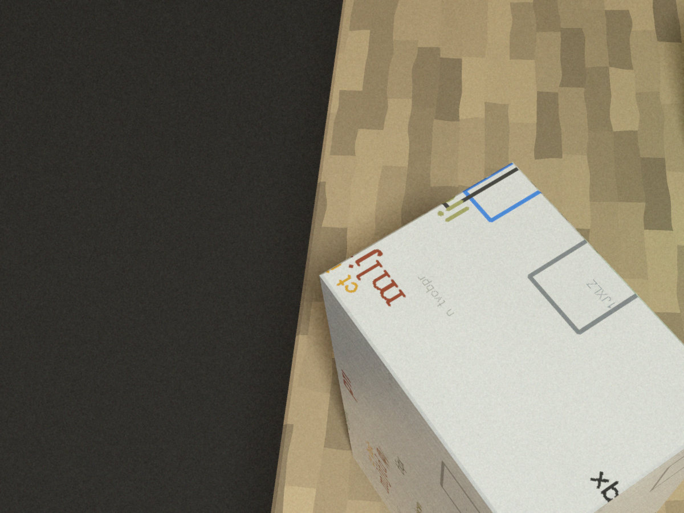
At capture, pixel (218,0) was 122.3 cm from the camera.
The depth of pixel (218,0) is 122.3 cm.
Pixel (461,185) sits 38.1 cm from the camera.
